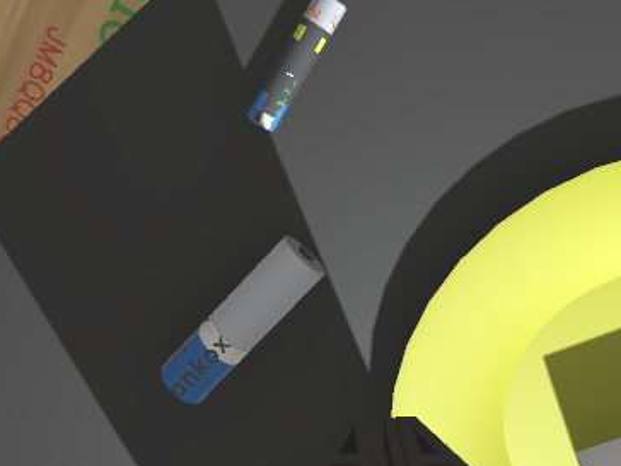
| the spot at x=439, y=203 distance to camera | 8.7 inches. |
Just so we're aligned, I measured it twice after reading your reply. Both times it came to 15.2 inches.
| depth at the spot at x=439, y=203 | 15.2 inches. |
